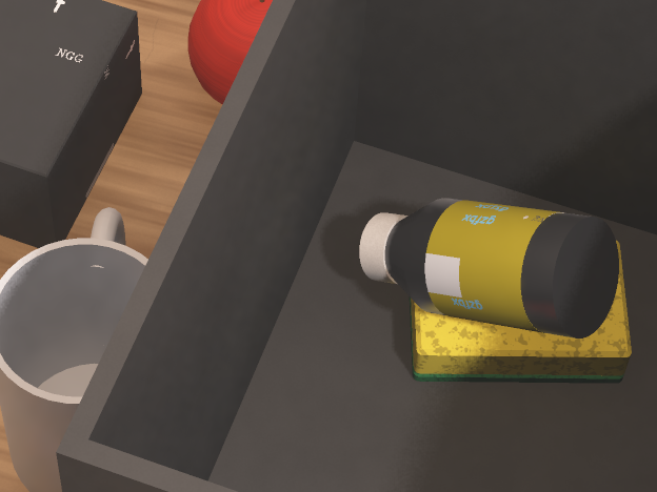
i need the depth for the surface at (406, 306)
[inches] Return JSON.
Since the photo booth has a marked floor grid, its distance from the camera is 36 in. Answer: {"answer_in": 36}
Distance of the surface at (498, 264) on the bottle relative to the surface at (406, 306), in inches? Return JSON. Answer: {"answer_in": 3.9}
